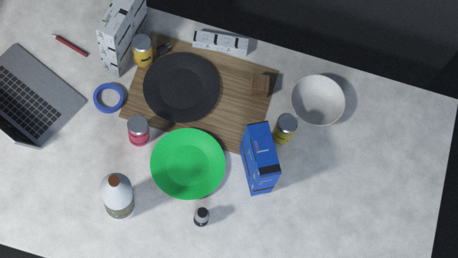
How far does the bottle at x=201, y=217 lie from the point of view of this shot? 2.01 metres
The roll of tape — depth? 2.23 metres
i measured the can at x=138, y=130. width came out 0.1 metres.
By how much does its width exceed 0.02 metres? 0.08 metres
